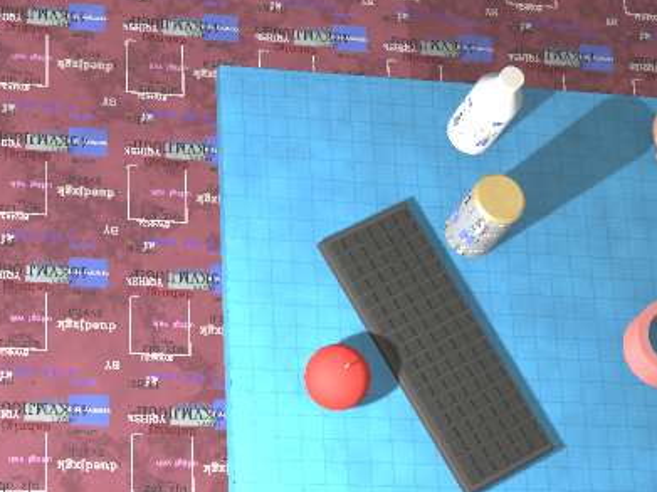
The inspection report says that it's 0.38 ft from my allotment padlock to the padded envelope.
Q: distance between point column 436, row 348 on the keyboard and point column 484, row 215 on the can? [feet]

That's roughly 0.6 ft.

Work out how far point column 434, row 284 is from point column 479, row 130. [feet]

Looks like 0.7 ft.

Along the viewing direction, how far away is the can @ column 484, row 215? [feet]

The can @ column 484, row 215 sits about 8.7 ft away.

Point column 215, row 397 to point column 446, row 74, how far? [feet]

My estimate is 2.4 ft.

